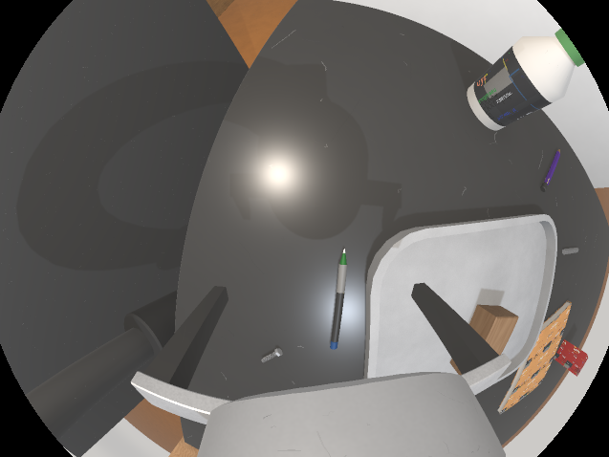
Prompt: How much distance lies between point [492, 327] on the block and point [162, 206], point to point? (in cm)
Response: 51.5cm.

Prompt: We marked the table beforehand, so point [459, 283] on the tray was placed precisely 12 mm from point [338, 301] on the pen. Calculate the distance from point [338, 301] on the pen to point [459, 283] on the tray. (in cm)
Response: 12 mm can't be right. It looks like about 12cm.

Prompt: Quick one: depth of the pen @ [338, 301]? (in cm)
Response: 16cm.

